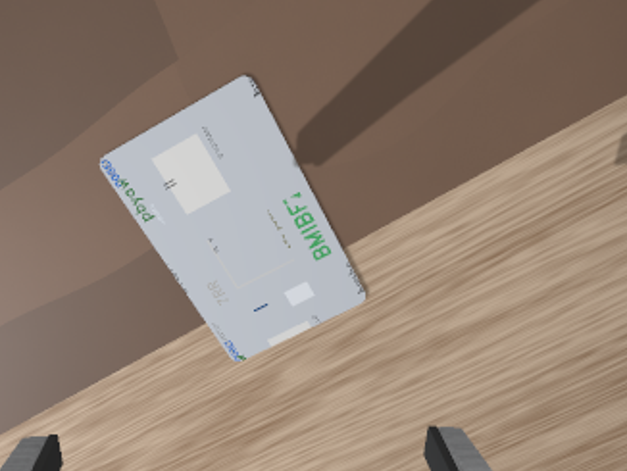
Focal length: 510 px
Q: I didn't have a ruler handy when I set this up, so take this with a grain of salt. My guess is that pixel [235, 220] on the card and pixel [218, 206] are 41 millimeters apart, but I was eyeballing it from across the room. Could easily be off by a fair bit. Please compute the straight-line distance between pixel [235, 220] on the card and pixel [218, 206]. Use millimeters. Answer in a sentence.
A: From pixel [235, 220] on the card to pixel [218, 206] it is 7 millimeters.
